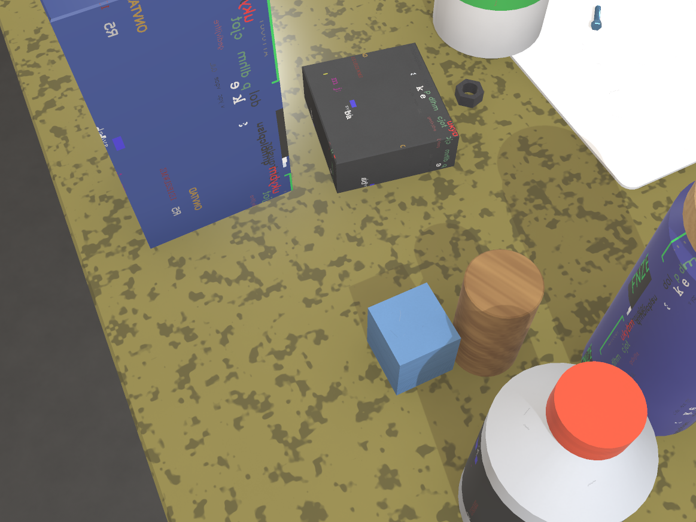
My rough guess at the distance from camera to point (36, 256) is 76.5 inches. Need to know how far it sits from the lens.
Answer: roughly 59.5 inches
